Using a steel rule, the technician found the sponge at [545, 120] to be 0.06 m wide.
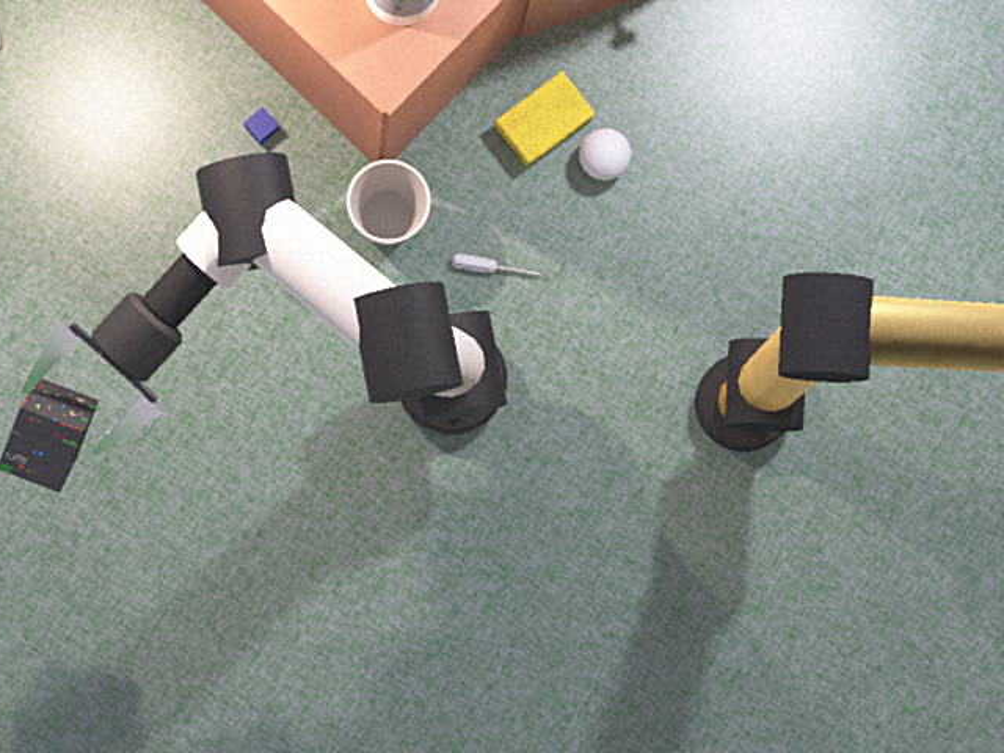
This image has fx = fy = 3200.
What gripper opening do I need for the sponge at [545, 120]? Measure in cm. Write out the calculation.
True span = 6.0 cm (as stated)
There's nothing to calculate: the width is 6.0 cm.
